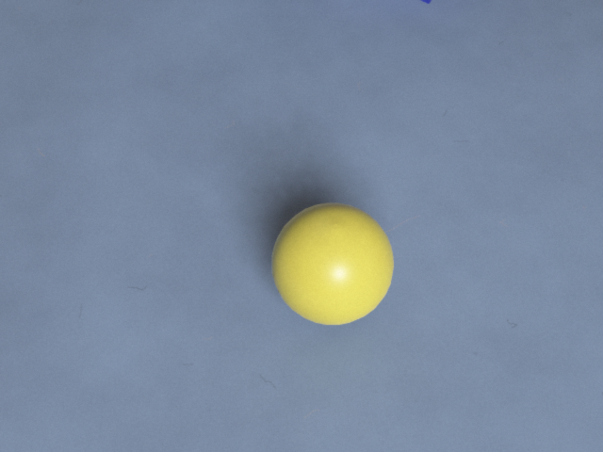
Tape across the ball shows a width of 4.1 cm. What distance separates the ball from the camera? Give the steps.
True size = 4.1 cm (given)
Edges: (272, 264), (393, 264)
Size in the image = 393 − 272 = 121 px
Focal length ≈ 1010 px
Distance from the camera = focal length × true size ÷ size in the image = 1010 × 4.1 ÷ 121 = 34.2 cm
